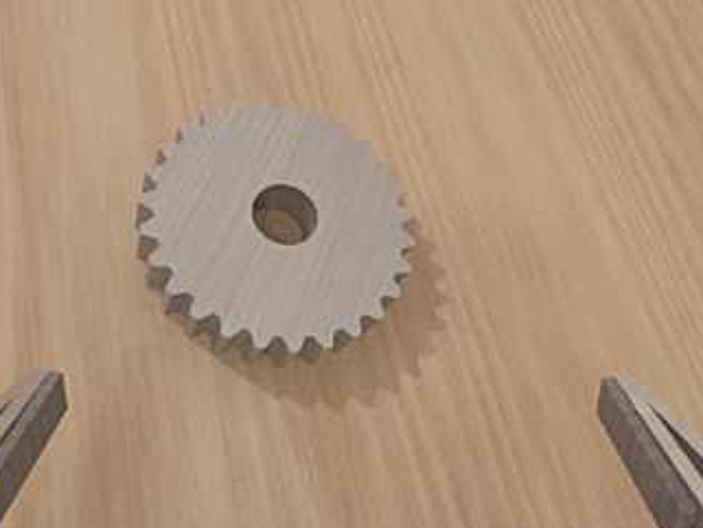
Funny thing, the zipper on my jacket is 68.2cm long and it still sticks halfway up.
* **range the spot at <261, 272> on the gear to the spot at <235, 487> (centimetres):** 3.8
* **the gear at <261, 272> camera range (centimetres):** 13.1
